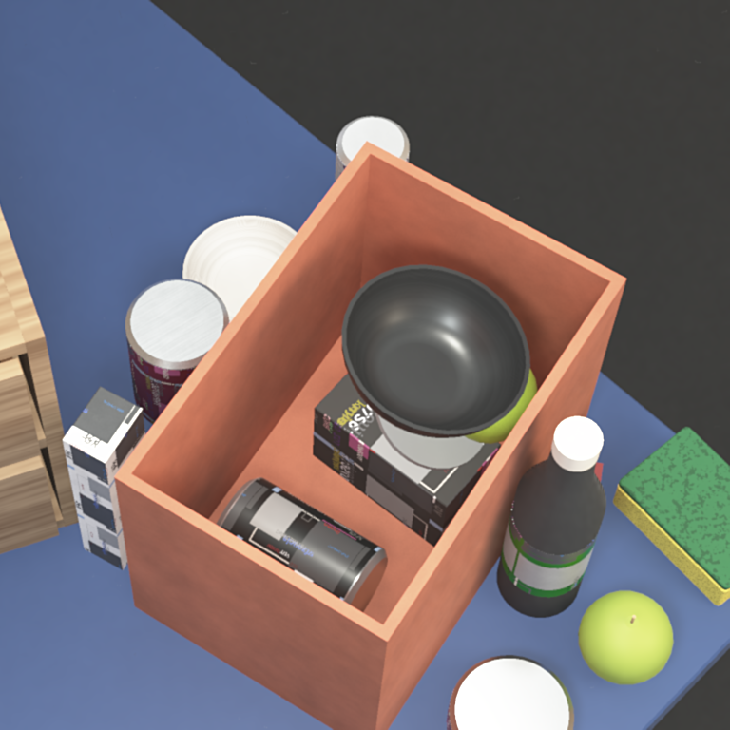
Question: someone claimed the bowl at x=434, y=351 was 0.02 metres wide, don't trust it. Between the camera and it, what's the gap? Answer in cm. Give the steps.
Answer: Real size ≈ 12.5 cm
Edges: (342, 351), (528, 351)
Size in pixels = 528 - 342 = 186 px
Focal length ≈ 2130 px
Depth = focal length · real size / size in pixels = 2130 · 12.5 / 186 = 143.1 cm
